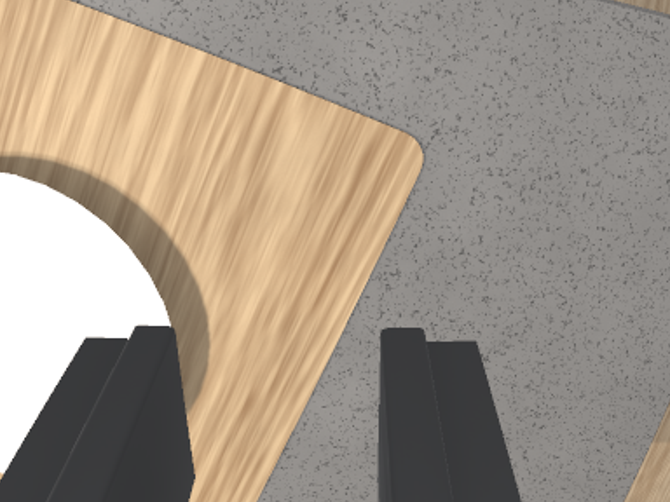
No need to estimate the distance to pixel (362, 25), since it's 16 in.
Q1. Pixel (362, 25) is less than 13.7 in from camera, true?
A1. No.

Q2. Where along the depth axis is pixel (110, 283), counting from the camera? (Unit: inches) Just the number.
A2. 17.8

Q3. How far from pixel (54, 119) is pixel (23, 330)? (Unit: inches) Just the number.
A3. 5.9

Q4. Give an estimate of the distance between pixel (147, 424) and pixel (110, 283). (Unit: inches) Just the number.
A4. 14.6

